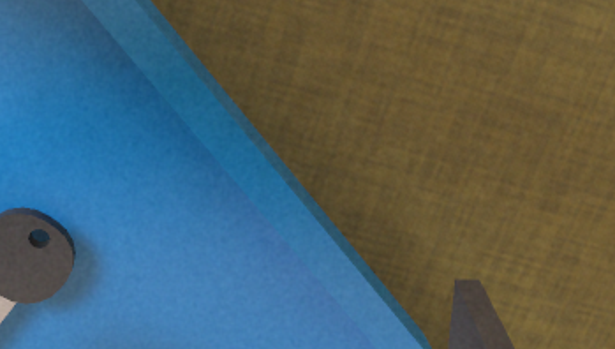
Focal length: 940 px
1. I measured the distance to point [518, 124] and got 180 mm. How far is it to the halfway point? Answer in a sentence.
Going by the figure you gave, it's 90 mm.
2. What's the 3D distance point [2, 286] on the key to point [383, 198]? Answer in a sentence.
The segment joining point [2, 286] on the key and point [383, 198] has a length of 75 mm.
